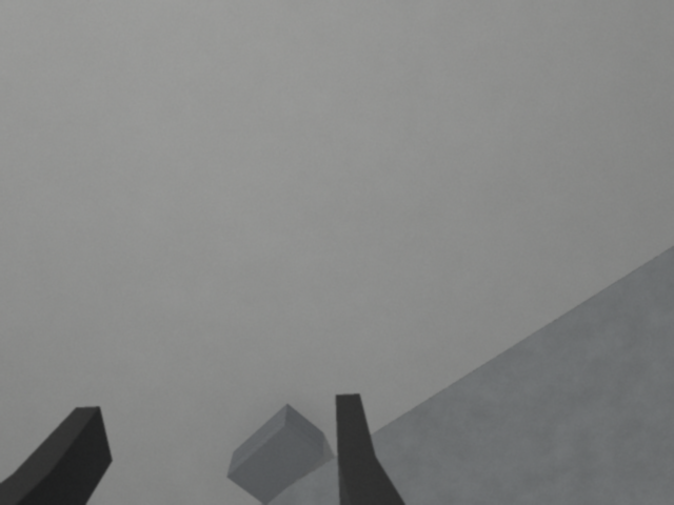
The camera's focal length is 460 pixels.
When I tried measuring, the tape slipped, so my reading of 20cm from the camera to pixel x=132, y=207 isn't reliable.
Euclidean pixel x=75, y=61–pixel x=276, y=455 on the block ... 24cm.
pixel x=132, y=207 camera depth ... 25cm.
